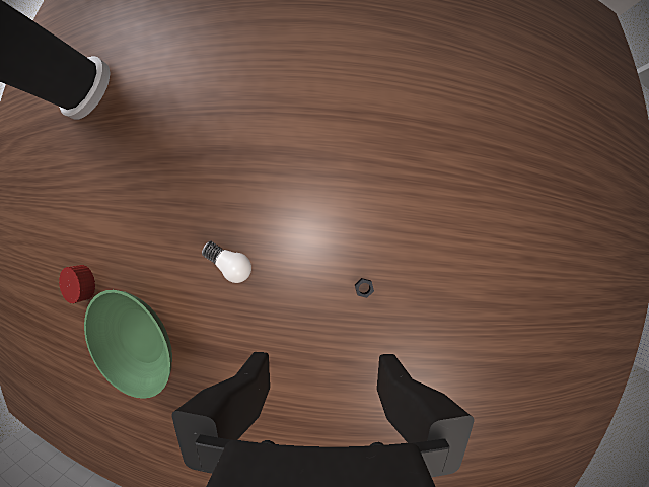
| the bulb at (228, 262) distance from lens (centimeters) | 24.9 |
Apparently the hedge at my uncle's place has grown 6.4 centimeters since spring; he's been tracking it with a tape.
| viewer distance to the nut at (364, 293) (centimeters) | 27 |
